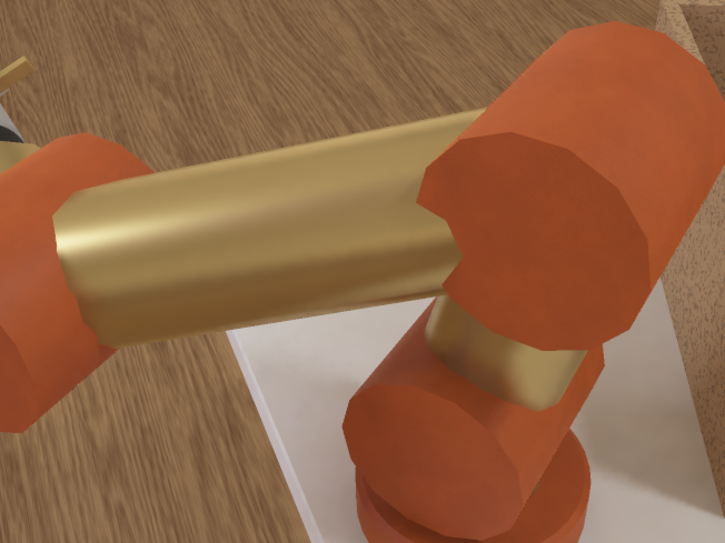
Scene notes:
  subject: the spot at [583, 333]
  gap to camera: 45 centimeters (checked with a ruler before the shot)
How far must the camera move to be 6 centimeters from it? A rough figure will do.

Going by the figure you gave, it's 39 centimeters.

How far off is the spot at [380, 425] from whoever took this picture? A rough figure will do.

It's 56 centimeters away.

